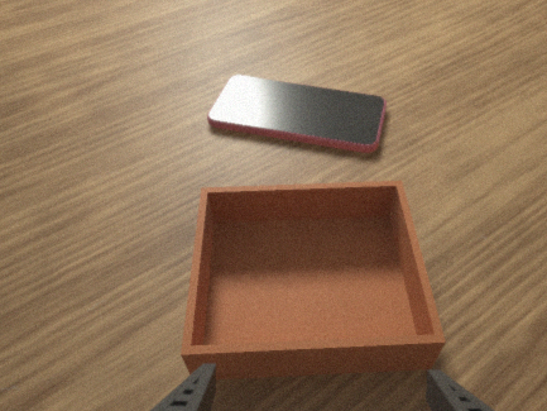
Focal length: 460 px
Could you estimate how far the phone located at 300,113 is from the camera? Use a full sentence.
The phone located at 300,113 is at a depth of 0.384 m.

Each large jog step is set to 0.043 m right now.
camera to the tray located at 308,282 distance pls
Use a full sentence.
In camera coordinates, the tray located at 308,282 has a depth of 0.284 m.

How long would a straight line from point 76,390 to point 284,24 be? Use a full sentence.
A straight line from point 76,390 to point 284,24 would be 0.399 m long.

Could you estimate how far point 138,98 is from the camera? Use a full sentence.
Relative to the camera, point 138,98 sits at a depth of 0.419 m.

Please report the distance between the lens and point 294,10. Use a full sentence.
Point 294,10 has a depth from the camera of 0.517 m.

